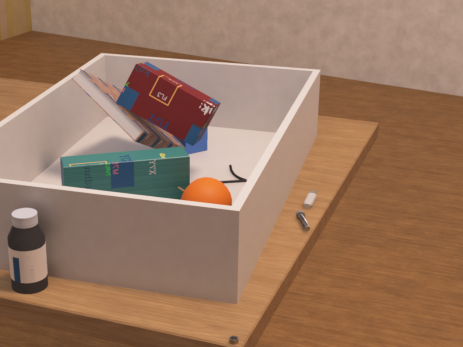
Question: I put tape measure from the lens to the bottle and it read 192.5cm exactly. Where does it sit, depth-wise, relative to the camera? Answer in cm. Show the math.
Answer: Depth ≈ 192.5 cm (your figure)
No estimate is needed, so the answer is 192.5 cm.
